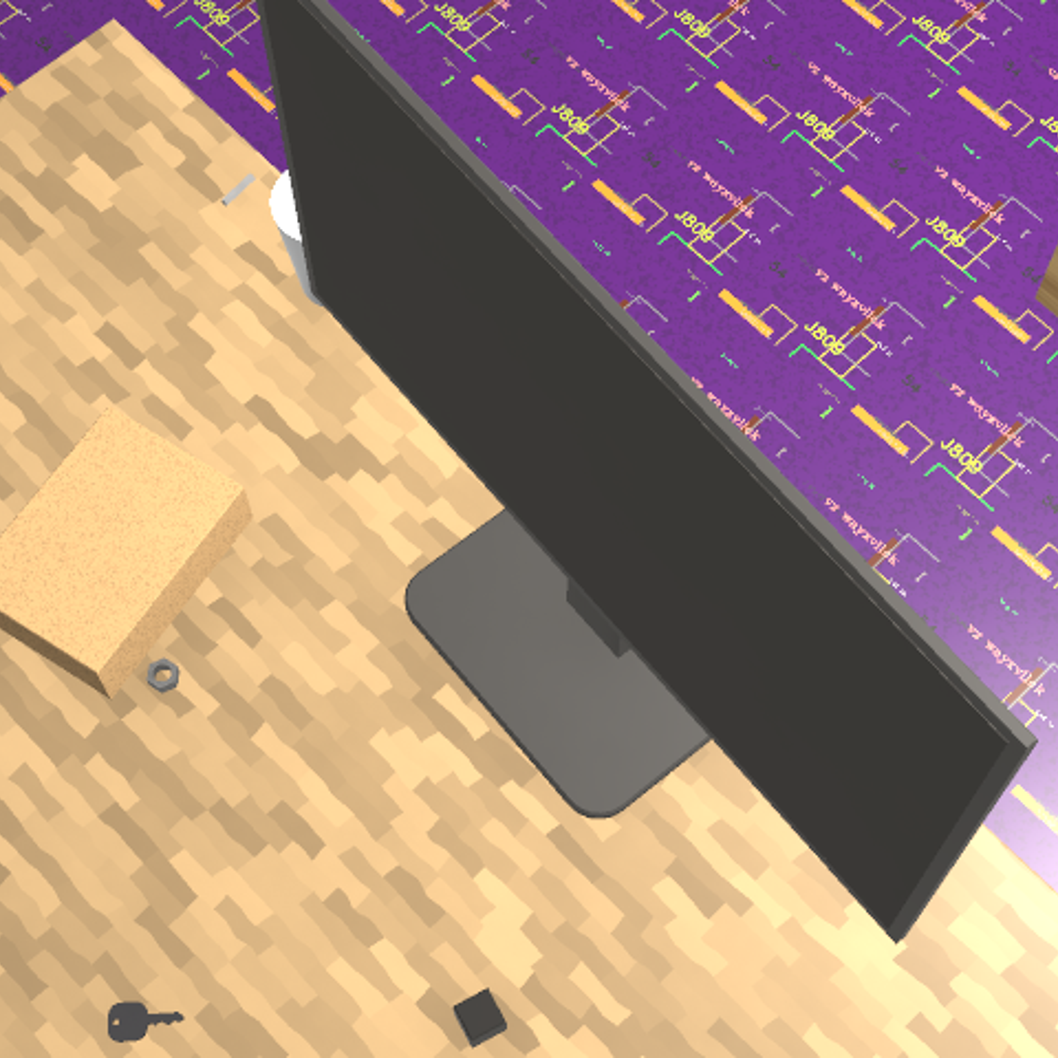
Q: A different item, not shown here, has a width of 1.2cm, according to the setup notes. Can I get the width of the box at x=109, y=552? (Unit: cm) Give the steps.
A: Distance ≈ 138.4 cm
Endpoints: (31, 646), (183, 452)
Size in the image = √((183 − 31)² + (646 − 452)²) = 246 px
Focal length ≈ 2060 px
True size = distance × size in the image / focal length = 138.4 × 246 / 2060 = 16.5 cm
